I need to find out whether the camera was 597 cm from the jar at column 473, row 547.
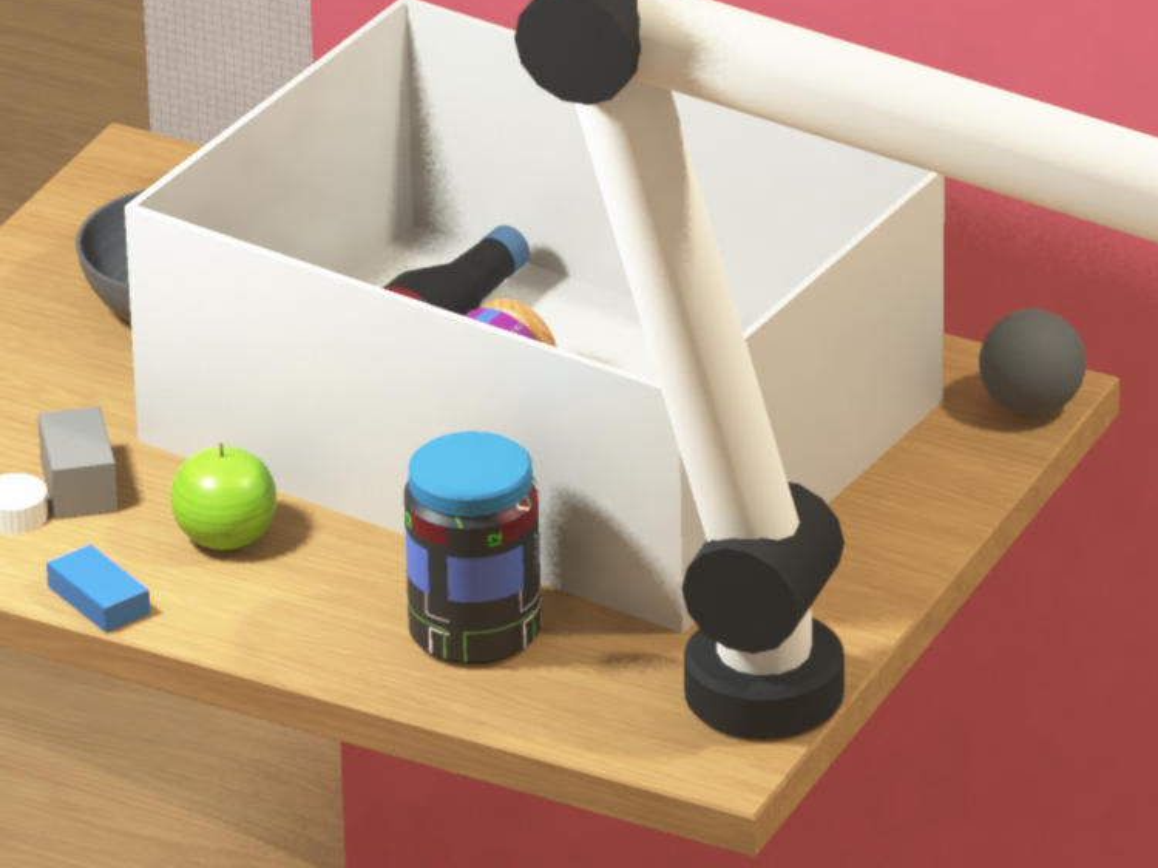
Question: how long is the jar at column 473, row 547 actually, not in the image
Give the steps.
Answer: Distance from the camera ≈ 489.3 cm
Edges: (469, 431), (475, 663)
Apparent size = √((475 − 469)² + (663 − 431)²) = 232 px
Focal length ≈ 8260 px
Real size = distance from the camera × apparent size ÷ focal length = 489.3 × 232 ÷ 8260 = 13.7 cm
